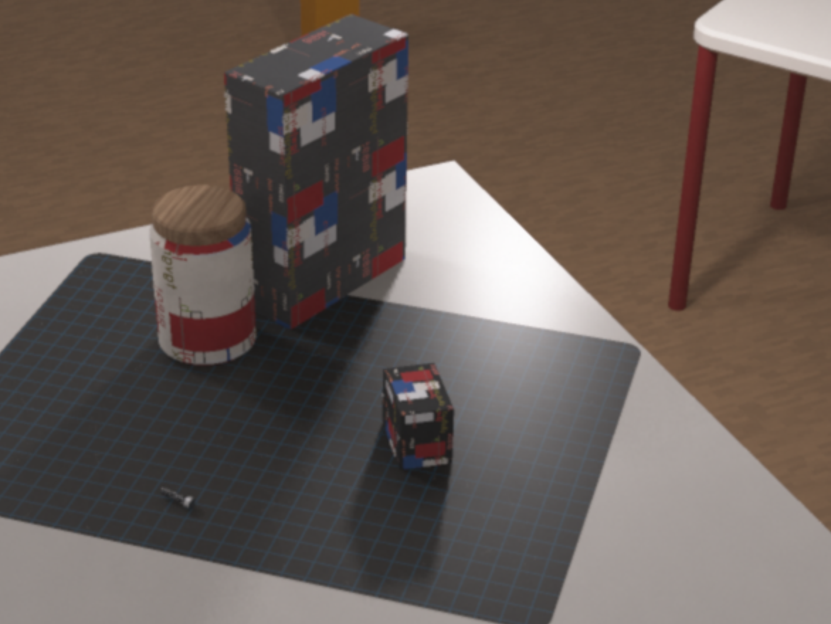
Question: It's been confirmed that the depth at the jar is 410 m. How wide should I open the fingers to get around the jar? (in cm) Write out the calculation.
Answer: 410 m can't be right, so I'll go by the picture.
Distance from the camera: about 134.6 cm
Edge pixels: (153, 278), (251, 272)
Apparent size = sqrt((251 - 153)^2 + (278 - 272)^2) = 98 px
Focal length: about 1710 px
Real size = distance from the camera * apparent size / focal length = 134.6 * 98 / 1710 = 7.7 cm
